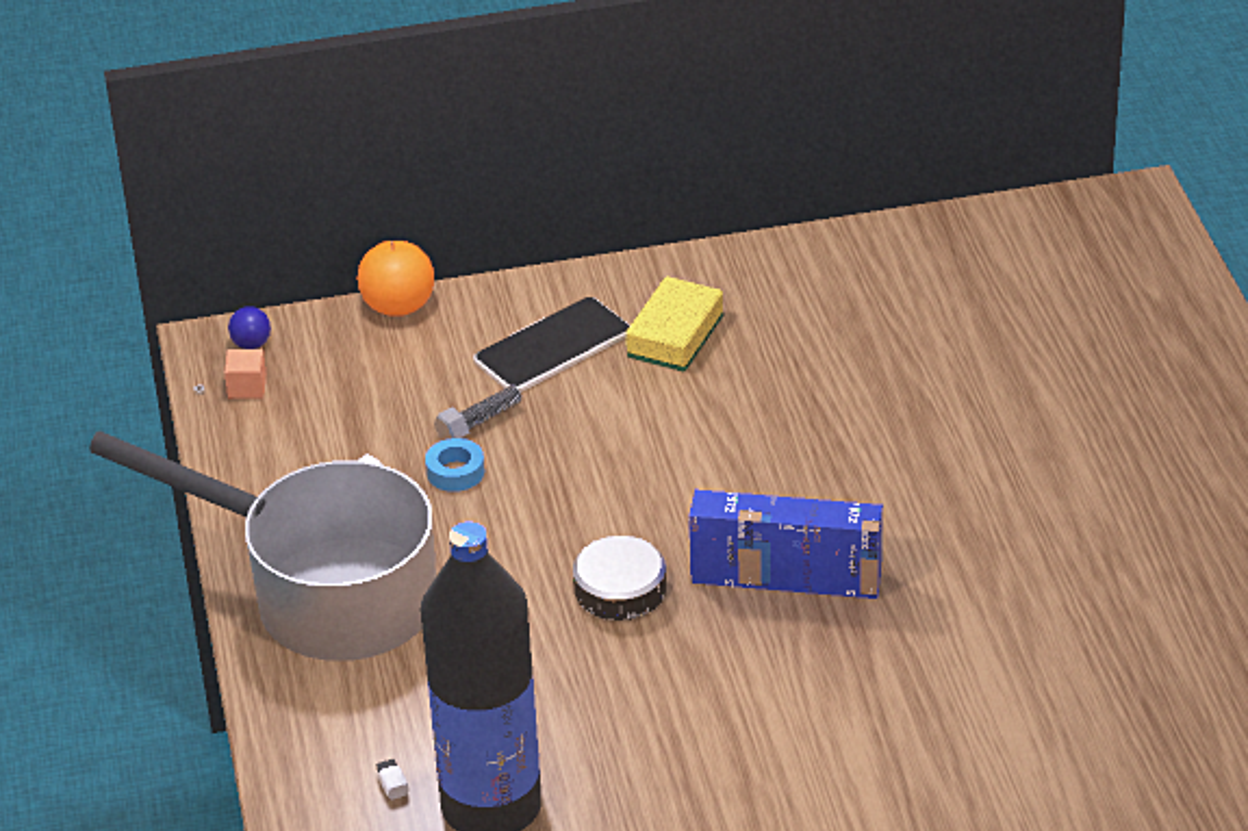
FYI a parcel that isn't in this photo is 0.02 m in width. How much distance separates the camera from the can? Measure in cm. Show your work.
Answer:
Actual span ~ 8.3 cm
Opposite edges: (574, 578), (665, 578)
Span in the image = 665 - 574 = 91 px
Focal length ~ 3440 px
Depth = focal length * actual span / span in the image = 3440 * 8.3 / 91 = 313.8 cm
